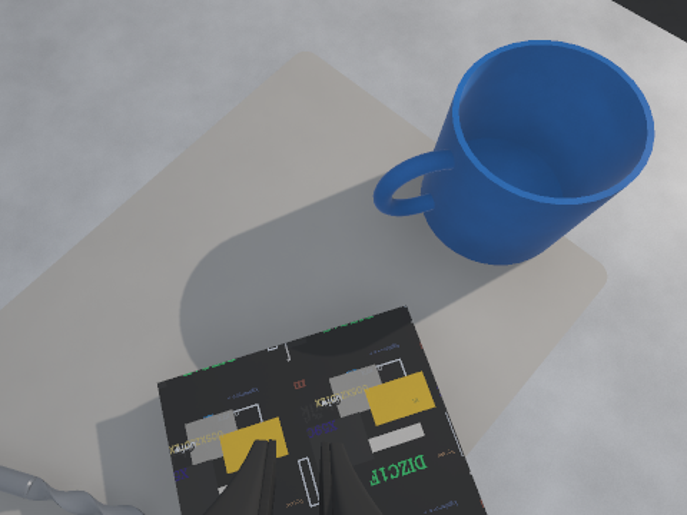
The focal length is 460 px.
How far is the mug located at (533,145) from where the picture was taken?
~30 cm.
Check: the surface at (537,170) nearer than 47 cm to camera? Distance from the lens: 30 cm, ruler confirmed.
Yes.
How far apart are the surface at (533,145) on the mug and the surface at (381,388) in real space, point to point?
~18.1 cm.
